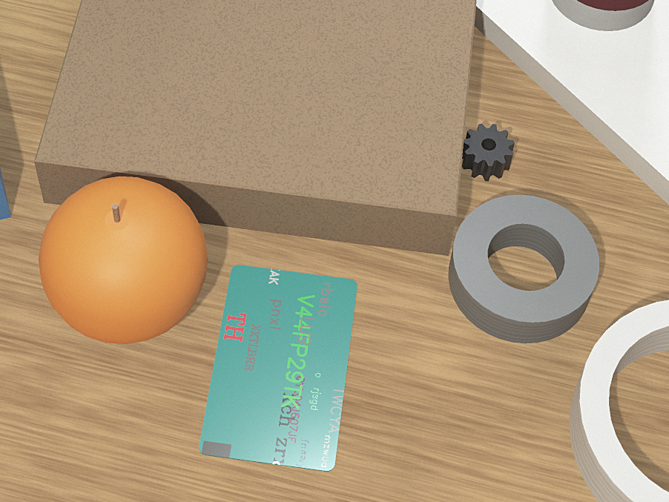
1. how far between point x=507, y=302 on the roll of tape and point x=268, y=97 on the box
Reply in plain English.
Estimated: 13.4 cm.
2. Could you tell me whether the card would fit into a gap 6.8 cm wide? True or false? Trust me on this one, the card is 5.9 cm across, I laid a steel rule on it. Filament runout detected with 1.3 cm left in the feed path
true
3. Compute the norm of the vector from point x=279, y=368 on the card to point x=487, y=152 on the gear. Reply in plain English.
It comes to 14.8 cm.
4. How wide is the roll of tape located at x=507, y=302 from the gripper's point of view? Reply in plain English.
6.5 cm wide.
